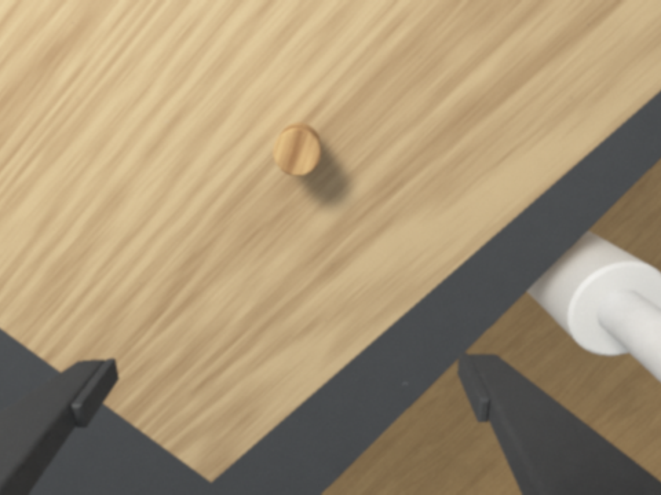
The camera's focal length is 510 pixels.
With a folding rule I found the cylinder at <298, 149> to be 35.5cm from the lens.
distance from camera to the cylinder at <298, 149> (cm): 35.5
